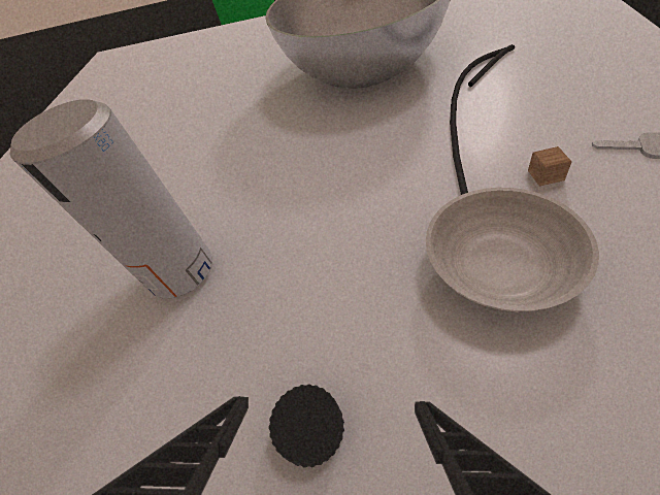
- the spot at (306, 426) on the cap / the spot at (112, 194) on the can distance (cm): 16.1
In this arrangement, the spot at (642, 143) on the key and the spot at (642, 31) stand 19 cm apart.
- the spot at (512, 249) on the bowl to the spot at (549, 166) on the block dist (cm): 7
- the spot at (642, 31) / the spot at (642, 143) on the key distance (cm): 19
